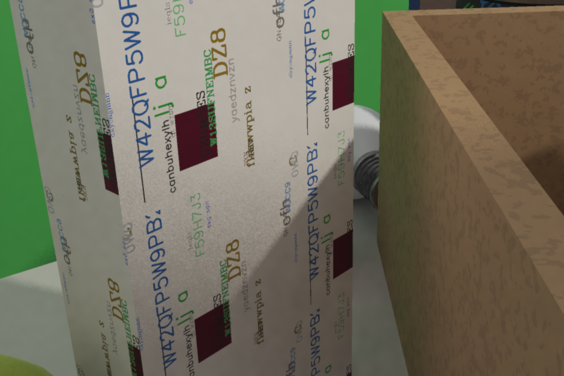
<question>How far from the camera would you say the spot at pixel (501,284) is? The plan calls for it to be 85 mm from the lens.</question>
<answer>It's 157 mm away.</answer>
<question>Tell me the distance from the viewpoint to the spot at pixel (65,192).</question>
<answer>Depth: 203 mm.</answer>
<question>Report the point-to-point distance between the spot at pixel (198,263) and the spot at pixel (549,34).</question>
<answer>Roughly 209 mm in a straight line.</answer>
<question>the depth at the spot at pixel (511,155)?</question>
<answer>About 181 mm from the camera.</answer>
